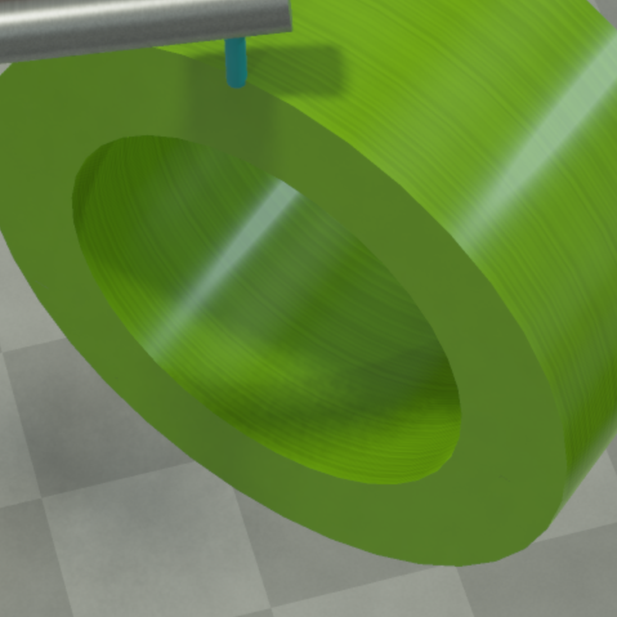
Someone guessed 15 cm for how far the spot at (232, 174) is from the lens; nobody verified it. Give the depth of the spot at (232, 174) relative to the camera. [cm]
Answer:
55.3 cm
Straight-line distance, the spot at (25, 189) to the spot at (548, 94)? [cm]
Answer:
9.8 cm
